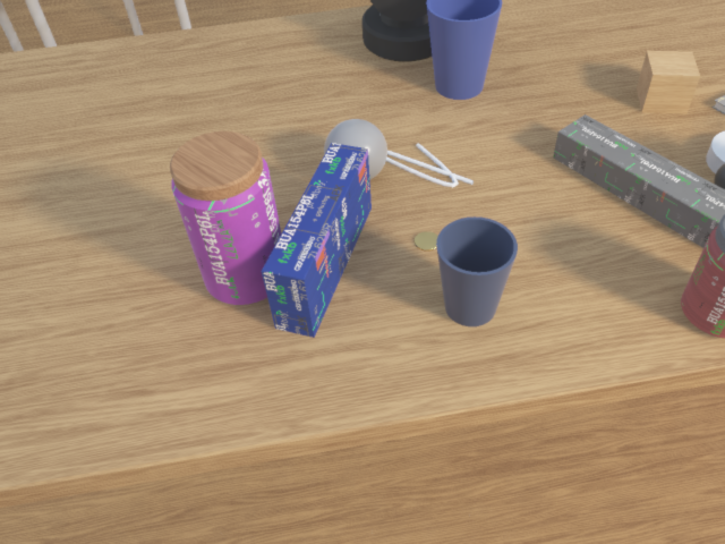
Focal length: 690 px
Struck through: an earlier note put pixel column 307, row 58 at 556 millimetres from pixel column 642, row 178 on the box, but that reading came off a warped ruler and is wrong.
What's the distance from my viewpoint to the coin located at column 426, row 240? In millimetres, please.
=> 689 millimetres
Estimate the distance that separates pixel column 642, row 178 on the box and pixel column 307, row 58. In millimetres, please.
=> 471 millimetres
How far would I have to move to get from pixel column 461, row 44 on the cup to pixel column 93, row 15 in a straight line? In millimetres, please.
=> 2123 millimetres
